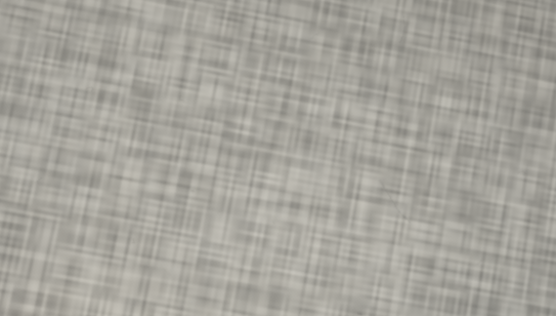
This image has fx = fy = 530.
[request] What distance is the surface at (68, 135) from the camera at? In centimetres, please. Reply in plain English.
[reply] Depth: 23.8 centimeters.
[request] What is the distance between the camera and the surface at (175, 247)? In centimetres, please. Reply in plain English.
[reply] It's 23.8 centimeters away.
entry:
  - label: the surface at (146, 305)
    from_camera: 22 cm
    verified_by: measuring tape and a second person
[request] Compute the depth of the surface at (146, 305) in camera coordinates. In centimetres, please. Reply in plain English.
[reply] Based on your figure, 22 centimeters.
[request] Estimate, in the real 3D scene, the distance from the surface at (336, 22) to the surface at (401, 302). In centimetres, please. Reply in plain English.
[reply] Straight line: 12.4 centimeters.
